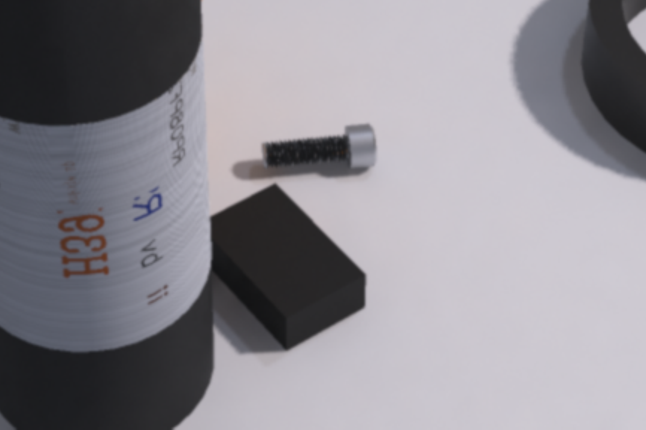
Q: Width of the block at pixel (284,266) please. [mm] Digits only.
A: 28
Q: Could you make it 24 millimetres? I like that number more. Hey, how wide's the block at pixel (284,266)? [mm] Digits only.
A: 28
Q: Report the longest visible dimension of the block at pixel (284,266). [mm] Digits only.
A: 44
